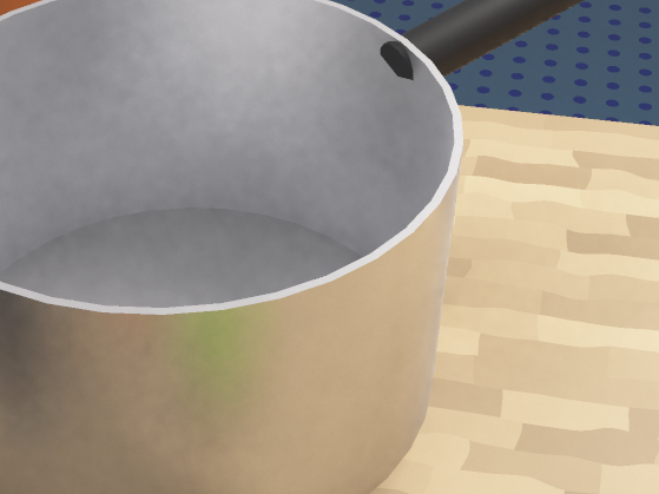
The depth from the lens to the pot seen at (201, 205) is 0.637 meters.
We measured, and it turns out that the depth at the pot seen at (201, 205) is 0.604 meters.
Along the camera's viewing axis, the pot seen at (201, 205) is 0.604 meters out.
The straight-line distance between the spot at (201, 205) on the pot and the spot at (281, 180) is 0.039 meters.
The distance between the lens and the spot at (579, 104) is 1.727 meters.
